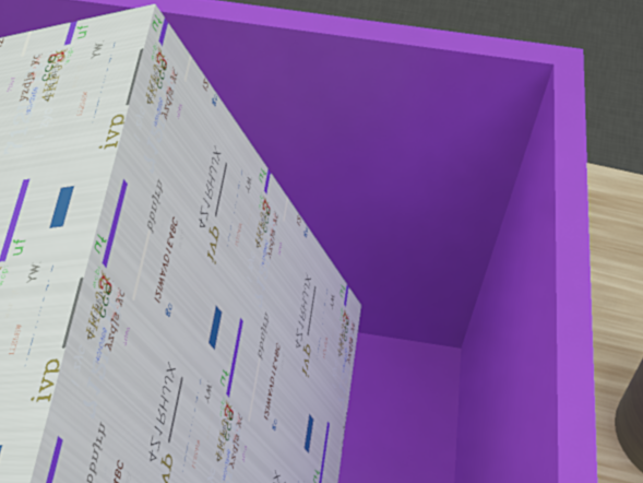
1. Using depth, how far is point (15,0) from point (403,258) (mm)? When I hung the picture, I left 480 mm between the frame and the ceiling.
191
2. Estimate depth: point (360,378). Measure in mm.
546
